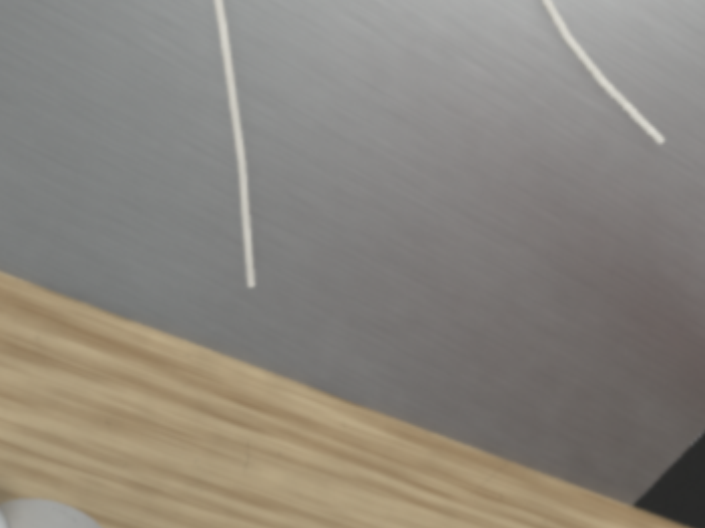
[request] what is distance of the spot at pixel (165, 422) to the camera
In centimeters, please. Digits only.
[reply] 48.1
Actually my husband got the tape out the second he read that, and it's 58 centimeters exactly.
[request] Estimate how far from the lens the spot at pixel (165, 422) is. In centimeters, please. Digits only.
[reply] 58
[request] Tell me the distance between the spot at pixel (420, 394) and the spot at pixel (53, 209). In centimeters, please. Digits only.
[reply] 24.8
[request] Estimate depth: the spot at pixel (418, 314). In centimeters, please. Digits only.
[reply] 53.7
